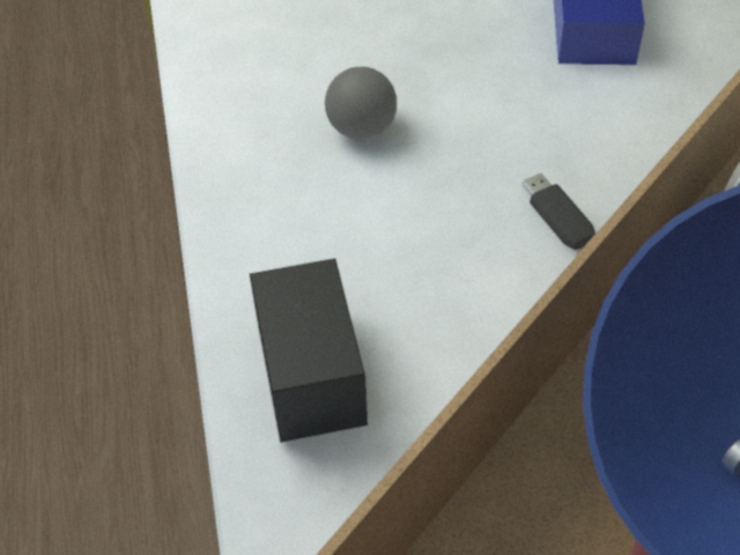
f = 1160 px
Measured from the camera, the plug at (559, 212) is 23 inches away.
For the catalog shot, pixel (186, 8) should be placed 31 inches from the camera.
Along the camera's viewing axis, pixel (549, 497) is 20 inches out.
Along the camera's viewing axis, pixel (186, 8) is 28 inches out.
